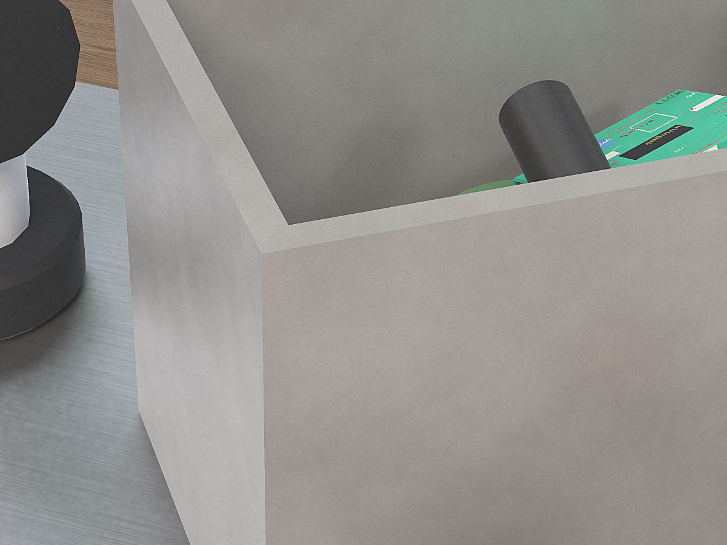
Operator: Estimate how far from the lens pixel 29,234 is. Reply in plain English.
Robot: Approximately 0.909 m.
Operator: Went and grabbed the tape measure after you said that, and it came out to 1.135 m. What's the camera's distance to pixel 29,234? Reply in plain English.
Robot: That's 1.135 m.
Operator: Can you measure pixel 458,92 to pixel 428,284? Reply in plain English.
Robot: It comes to 0.266 m.
